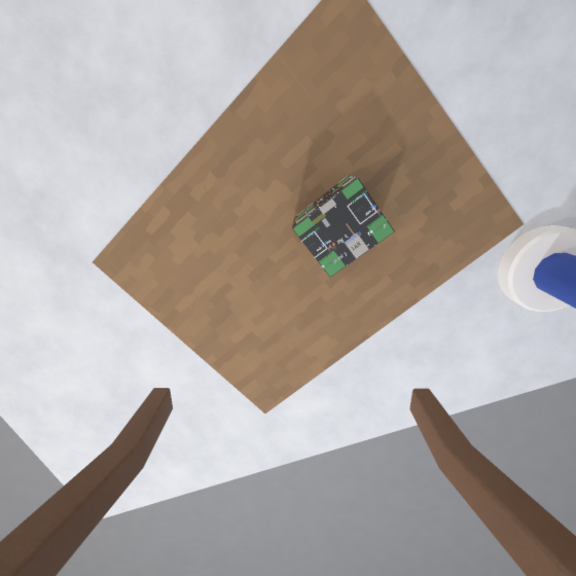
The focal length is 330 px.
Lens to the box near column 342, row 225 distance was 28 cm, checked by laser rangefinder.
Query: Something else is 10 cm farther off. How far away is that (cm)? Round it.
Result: 38 cm
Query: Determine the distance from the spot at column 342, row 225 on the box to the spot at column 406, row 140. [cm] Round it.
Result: 12 cm
